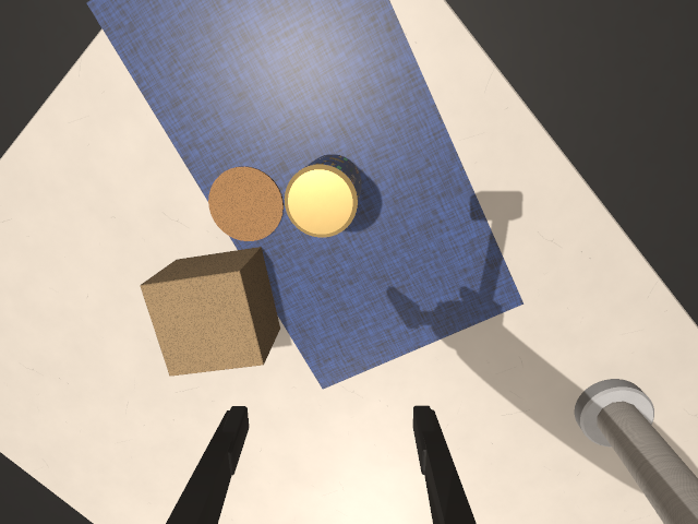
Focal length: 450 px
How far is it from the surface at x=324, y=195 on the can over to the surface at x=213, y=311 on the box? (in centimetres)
18.1 centimetres
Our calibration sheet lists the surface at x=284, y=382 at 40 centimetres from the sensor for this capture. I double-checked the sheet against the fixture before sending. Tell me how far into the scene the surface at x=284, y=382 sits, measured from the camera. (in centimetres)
40 centimetres
